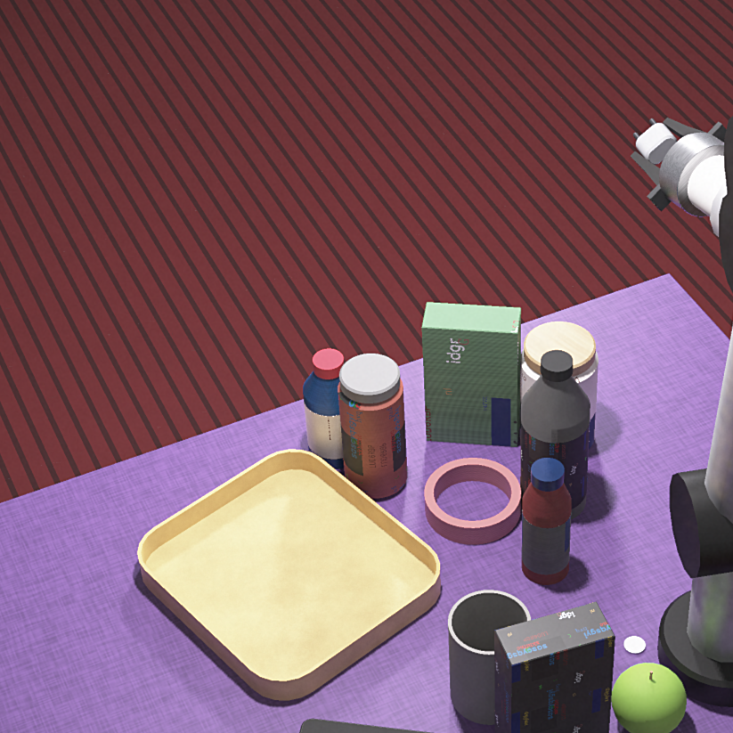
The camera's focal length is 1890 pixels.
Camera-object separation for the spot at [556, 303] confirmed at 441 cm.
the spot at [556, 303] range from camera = 441 cm.
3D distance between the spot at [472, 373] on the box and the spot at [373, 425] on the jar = 16 cm.
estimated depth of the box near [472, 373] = 248 cm.
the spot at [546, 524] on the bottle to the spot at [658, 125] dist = 50 cm.
